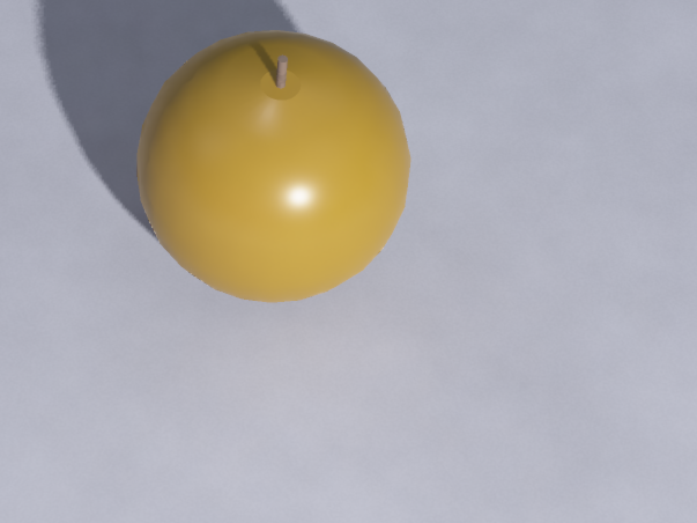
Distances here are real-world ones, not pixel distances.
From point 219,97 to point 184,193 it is 26mm.
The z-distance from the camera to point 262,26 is 845mm.
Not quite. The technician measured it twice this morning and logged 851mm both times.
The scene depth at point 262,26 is 851mm.
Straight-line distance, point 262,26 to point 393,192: 111mm.
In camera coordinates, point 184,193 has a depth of 748mm.
